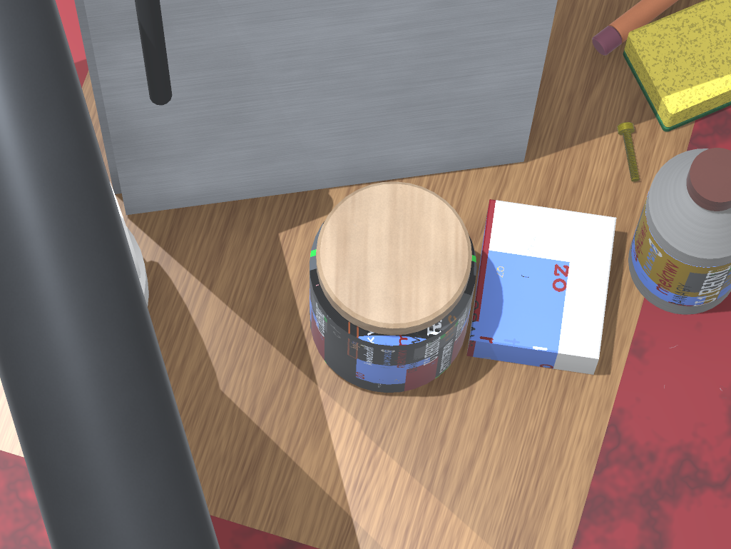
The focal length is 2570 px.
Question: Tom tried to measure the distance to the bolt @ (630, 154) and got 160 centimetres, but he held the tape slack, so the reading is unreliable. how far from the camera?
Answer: 145.3 centimetres

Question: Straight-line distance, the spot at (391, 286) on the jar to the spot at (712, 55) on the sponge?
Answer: 26.2 centimetres

